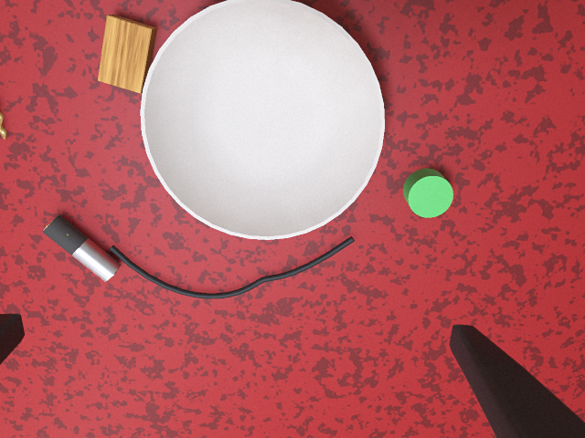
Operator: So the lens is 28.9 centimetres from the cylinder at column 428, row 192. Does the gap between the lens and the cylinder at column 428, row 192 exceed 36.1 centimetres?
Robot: No
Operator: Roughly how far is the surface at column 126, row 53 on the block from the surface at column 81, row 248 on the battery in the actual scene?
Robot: 12.7 centimetres
